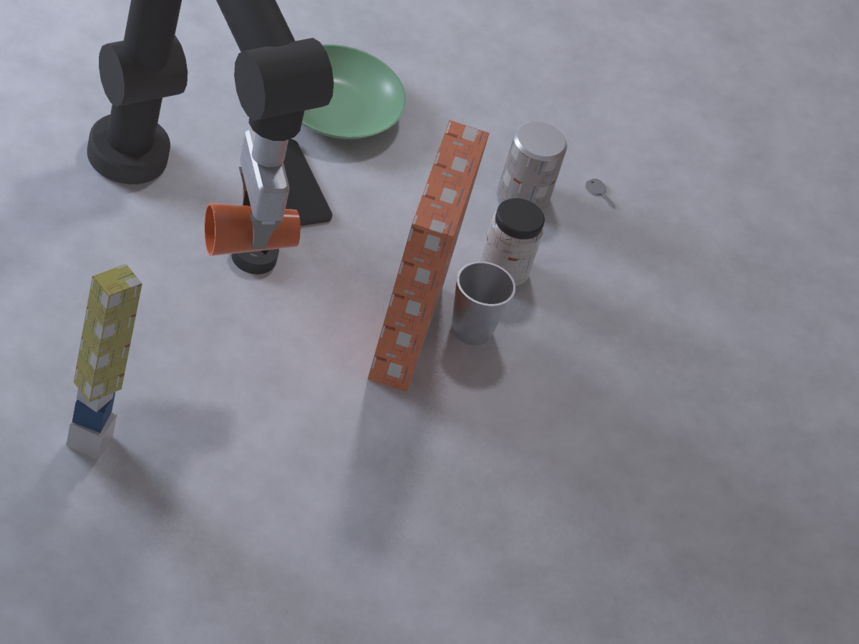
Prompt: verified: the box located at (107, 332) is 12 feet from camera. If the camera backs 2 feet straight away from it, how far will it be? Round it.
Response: 14 feet.

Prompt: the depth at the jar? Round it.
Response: Approximately 13 feet.

